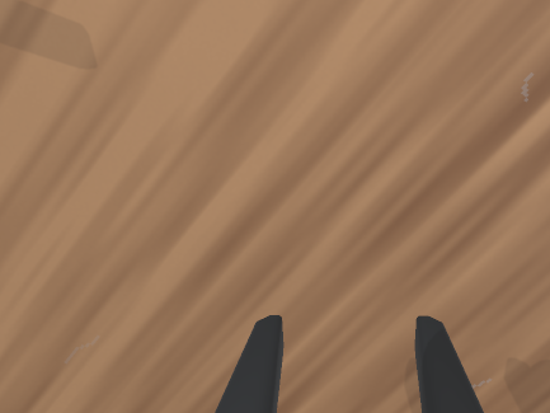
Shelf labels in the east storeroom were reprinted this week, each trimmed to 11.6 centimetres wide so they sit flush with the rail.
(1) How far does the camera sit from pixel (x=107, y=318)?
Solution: ~15.5 centimetres.
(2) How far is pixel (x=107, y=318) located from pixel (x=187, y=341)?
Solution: ~1.6 centimetres.
